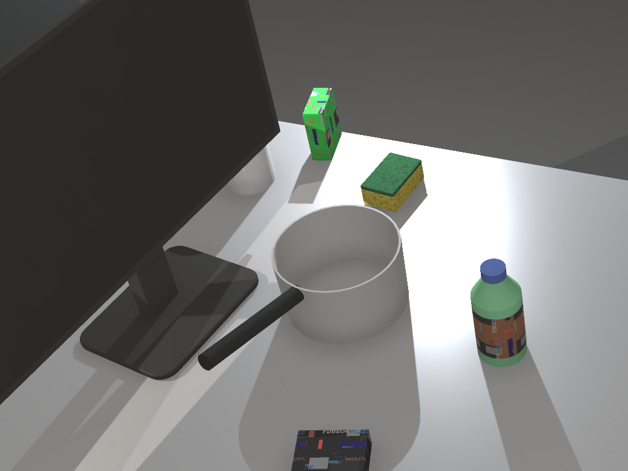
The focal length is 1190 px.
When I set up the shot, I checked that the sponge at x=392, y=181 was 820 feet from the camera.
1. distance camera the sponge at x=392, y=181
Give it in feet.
That 820 feet doesn't fit this picture. I'd estimate 5.6 feet.
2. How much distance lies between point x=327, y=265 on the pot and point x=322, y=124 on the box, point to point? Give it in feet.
0.8 feet.
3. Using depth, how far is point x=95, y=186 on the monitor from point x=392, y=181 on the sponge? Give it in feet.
1.5 feet.
